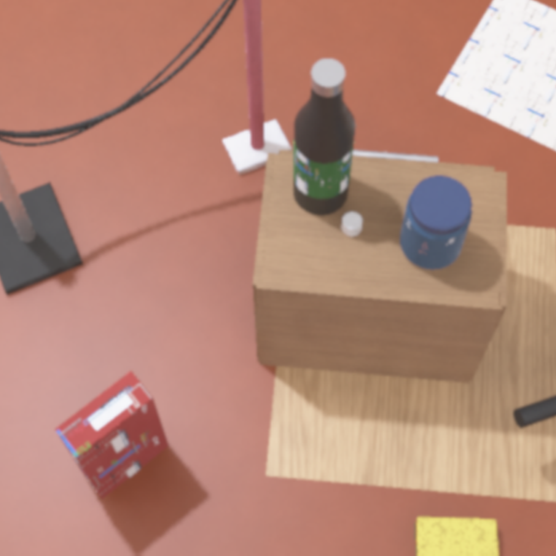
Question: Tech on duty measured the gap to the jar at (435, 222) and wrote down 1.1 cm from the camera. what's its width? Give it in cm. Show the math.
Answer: 1.1 cm can't be right, so I'll go by the picture.
Distance ≈ 112.6 cm
Endpoints: (405, 216), (468, 229)
Size in the image = √((468 − 405)² + (229 − 216)²) = 64 px
Focal length ≈ 1150 px
Actual size = distance × size in the image / focal length = 112.6 × 64 / 1150 = 6.3 cm
